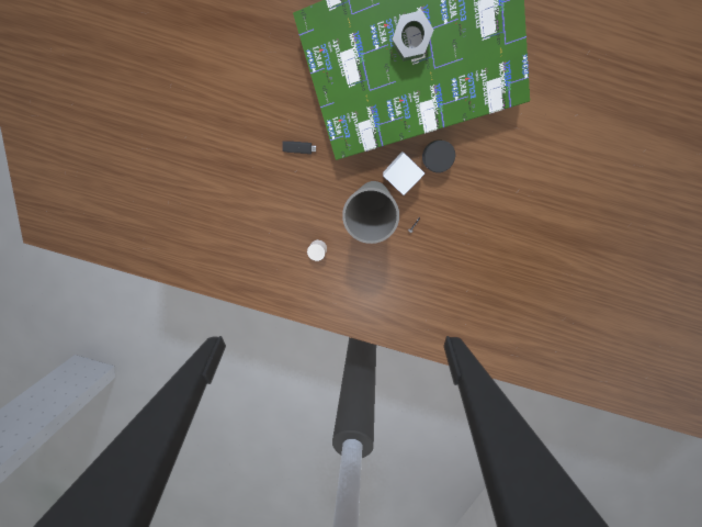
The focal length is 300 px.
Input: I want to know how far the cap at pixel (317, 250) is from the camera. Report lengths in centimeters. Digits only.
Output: 47.5
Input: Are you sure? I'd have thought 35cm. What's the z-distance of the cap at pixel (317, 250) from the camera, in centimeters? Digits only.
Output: 47.5
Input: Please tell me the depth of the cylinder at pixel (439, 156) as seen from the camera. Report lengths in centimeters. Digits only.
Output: 40
